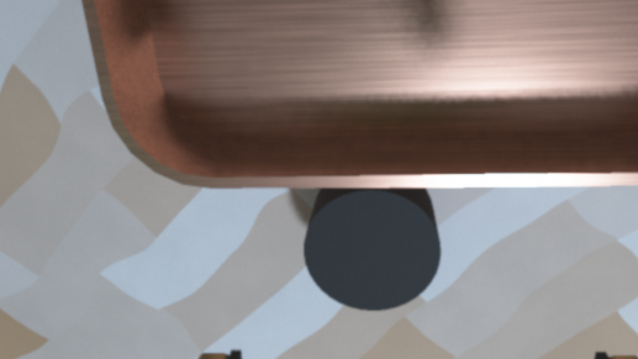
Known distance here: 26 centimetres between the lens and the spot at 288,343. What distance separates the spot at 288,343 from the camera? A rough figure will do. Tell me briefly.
The spot at 288,343 has a depth from the camera of 26 centimetres.

